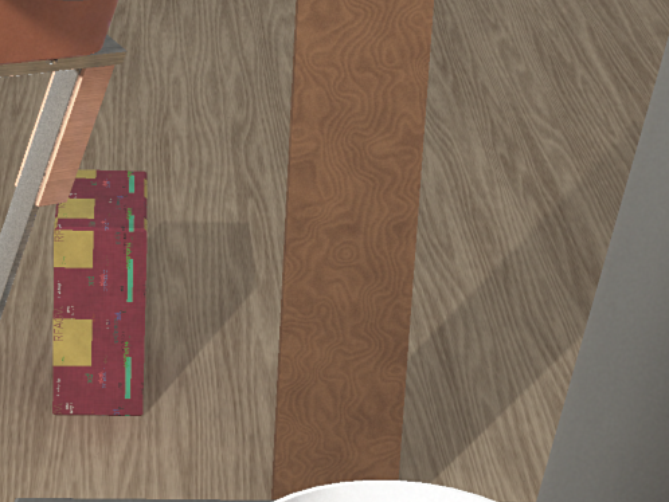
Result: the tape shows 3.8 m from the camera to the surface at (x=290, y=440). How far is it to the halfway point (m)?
1.9 m

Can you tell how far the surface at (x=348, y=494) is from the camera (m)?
1.5 m

